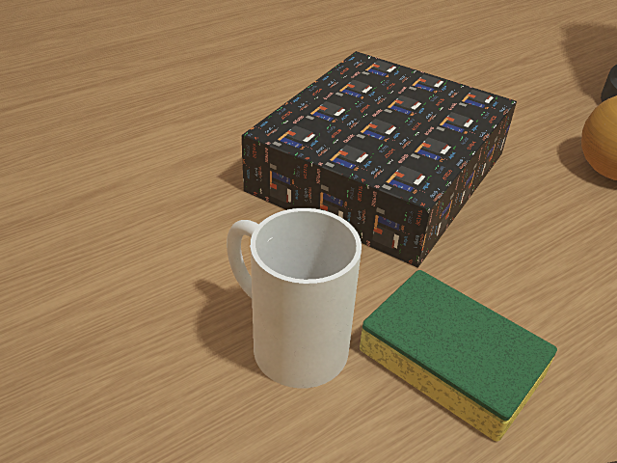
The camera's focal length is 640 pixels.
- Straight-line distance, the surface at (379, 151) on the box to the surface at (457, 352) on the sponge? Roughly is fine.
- Around 19 cm.
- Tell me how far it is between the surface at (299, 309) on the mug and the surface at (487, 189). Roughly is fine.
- ~29 cm
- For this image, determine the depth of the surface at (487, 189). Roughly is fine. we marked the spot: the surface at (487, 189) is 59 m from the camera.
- Roughly 59 cm. The 59 m figure must have the wrong number or unit.
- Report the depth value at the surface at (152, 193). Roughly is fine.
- Maybe 57 cm.
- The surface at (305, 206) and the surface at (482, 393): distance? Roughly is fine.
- 22 cm
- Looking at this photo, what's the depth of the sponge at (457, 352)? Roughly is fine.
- It's about 41 cm away.
